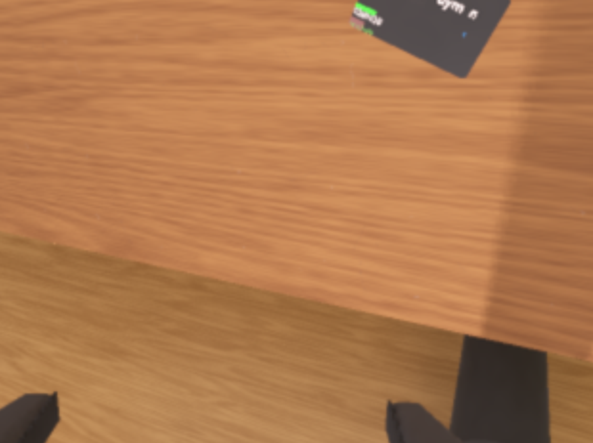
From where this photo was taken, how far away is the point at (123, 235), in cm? 53.4
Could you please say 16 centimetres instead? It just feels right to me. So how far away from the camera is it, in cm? 53.4
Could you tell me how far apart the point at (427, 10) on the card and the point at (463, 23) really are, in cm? 2.4
